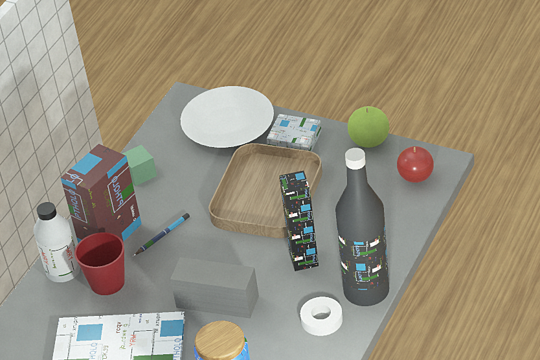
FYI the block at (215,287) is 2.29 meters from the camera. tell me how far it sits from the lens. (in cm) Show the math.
Distance ≈ 229.0 cm, as given
No estimate is needed, so the answer is 229.0 cm.
